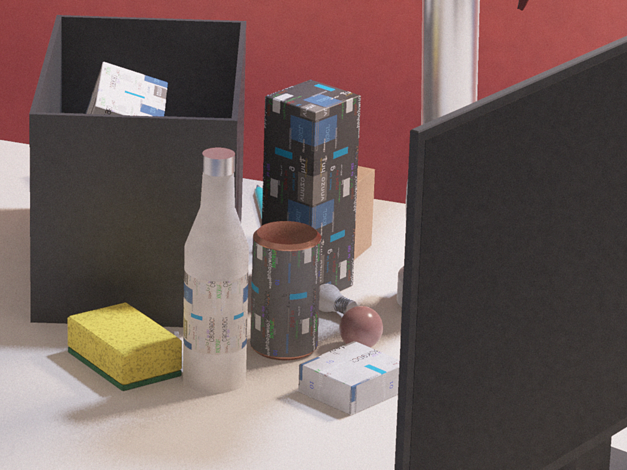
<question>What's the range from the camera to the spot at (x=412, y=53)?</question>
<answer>3.5 m.</answer>
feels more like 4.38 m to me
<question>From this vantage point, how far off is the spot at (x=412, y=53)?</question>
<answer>3.5 m.</answer>
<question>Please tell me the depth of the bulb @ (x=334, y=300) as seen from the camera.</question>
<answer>2.95 m.</answer>
